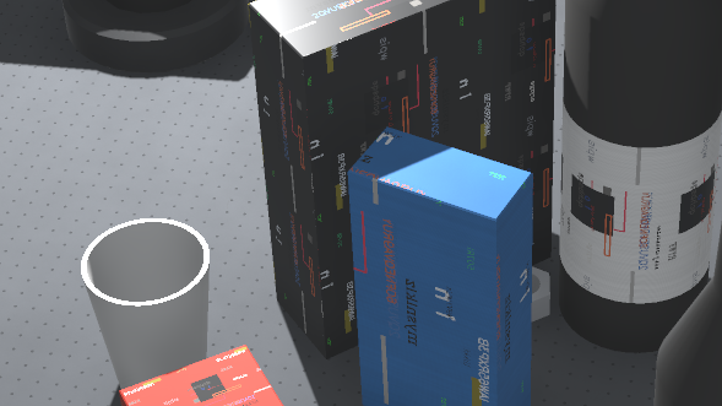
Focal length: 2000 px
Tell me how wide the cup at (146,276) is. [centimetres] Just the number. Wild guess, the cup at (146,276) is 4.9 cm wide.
6.7
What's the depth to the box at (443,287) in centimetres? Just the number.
105
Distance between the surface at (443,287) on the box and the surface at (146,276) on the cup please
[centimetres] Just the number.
19.8
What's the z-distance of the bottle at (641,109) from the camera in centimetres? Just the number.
105.7
